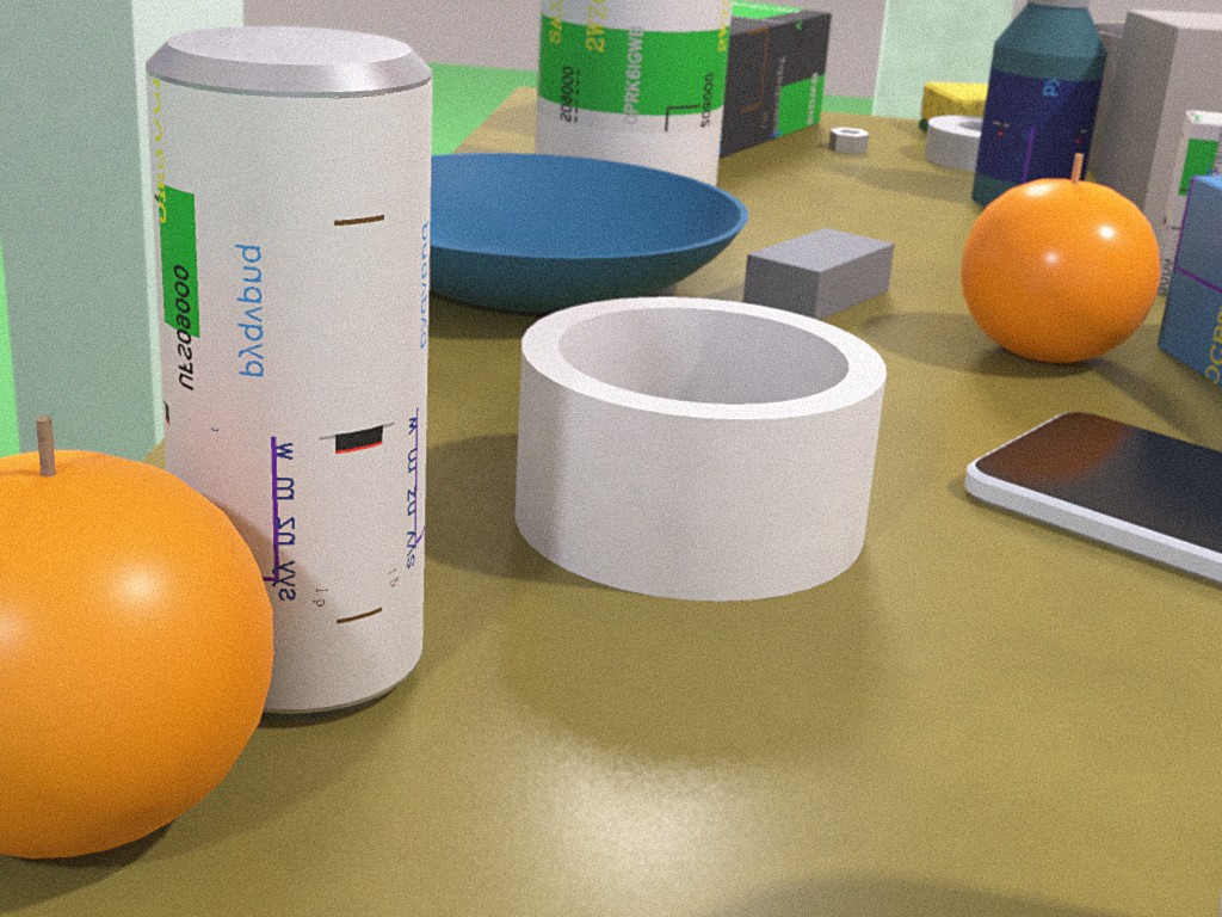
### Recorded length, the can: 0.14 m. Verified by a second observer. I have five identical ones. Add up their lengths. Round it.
0.7 m

